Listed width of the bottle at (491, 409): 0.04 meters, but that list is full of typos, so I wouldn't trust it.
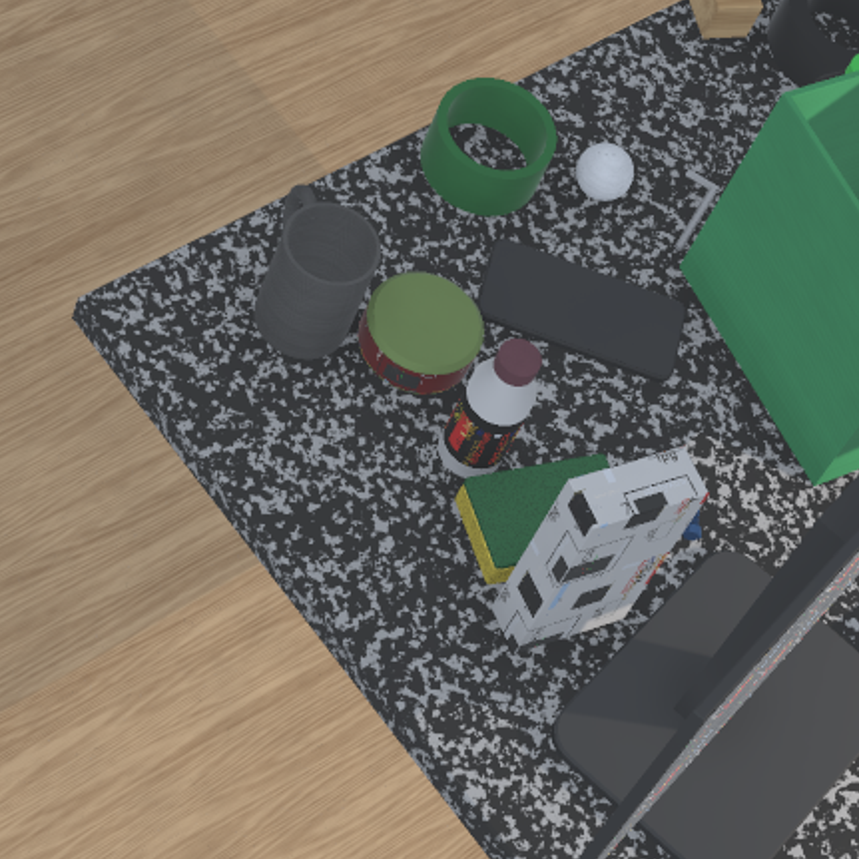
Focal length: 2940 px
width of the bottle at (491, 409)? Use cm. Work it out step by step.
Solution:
Distance ≈ 198.2 cm
Edge pixels: (462, 392), (521, 422)
Span in pixels = √((521 − 462)² + (422 − 392)²) = 66 px
Real span = distance × span in pixels ÷ focal length = 198.2 × 66 ÷ 2940 = 4.4 cm
